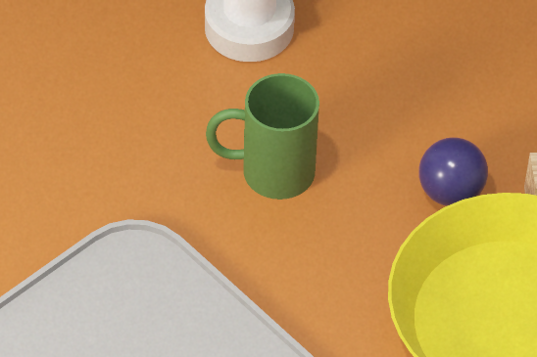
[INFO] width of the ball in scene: 0.06 meters
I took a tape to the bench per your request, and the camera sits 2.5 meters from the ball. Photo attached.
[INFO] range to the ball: 2.5 meters
